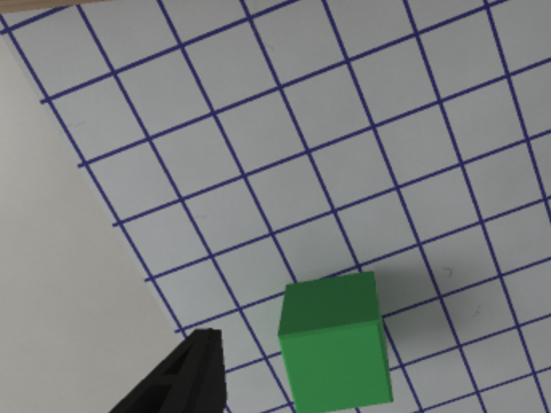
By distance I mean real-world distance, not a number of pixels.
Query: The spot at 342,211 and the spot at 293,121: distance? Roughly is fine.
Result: Approximately 4 cm.
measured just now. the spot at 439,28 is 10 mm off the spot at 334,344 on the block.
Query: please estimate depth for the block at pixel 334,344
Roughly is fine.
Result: Approximately 18 cm.
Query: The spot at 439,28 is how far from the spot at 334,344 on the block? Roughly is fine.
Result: I think there's been a mix-up: it looks like 10 cm, not 10 mm.
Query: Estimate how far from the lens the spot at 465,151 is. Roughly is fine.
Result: Approximately 19 cm.
